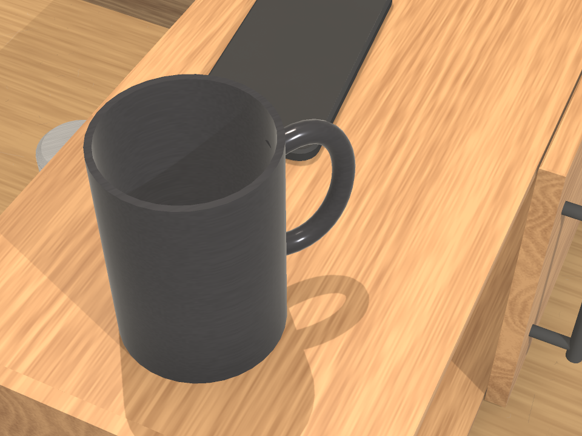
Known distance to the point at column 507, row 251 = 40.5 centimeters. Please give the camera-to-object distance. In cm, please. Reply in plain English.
It's 40.5 centimeters away.

